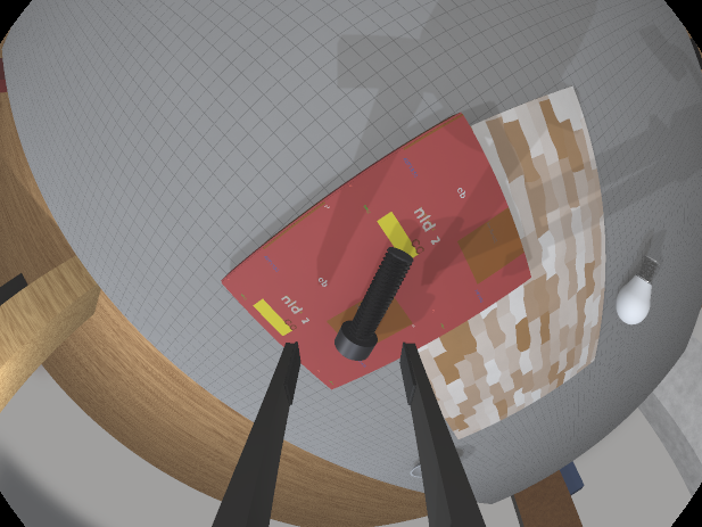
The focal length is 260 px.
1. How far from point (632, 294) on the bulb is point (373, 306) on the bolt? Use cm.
29 centimeters.
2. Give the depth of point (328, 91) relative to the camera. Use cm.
13 centimeters.
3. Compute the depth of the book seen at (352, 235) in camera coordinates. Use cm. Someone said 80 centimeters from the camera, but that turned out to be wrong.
14 centimeters.
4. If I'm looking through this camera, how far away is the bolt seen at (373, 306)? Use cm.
14 centimeters.
